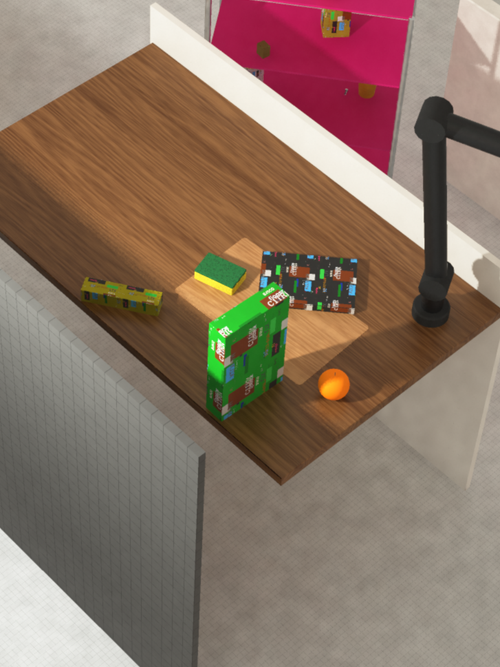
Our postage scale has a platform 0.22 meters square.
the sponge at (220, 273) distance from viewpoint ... 4.49 meters.
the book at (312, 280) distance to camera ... 4.51 meters.
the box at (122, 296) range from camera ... 4.42 meters.
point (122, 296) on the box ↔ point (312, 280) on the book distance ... 0.48 meters.
